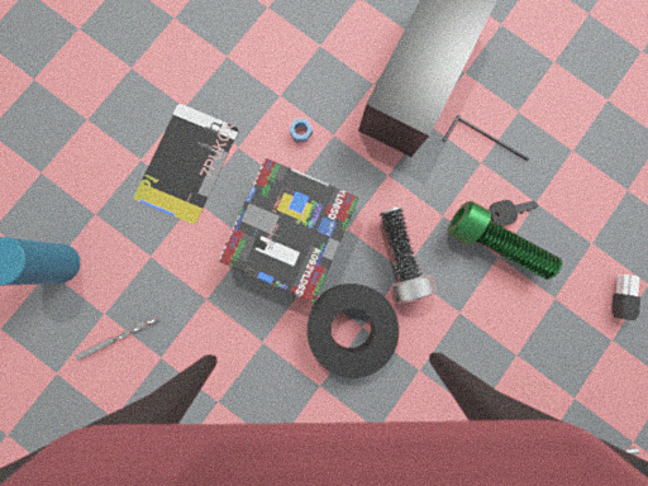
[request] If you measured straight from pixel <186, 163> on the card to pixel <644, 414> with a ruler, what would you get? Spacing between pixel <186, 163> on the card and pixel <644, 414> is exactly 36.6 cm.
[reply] 36.6 cm.
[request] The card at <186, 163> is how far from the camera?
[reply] Roughly 25 cm.
